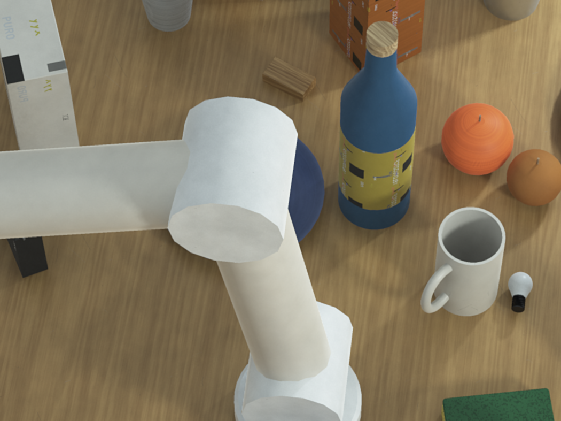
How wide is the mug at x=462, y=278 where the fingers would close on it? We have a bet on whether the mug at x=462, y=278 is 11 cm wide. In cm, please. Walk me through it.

Depth ≈ 228.4 cm
Edges: (436, 255), (500, 272)
Size in pixels = √((500 - 436)² + (272 - 255)²) = 66 px
Focal length ≈ 2290 px
Real size = depth · size in pixels / focal length = 228.4 · 66 / 2290 = 6.6 cm
